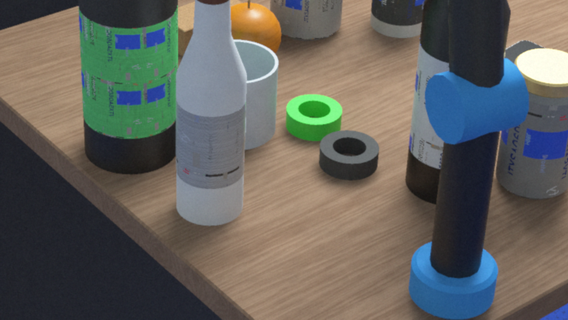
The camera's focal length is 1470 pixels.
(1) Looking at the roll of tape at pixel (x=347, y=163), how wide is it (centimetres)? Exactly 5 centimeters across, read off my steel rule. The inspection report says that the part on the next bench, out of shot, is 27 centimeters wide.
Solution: 5 centimeters
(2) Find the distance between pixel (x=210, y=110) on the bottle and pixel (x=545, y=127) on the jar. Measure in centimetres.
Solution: around 28 centimeters
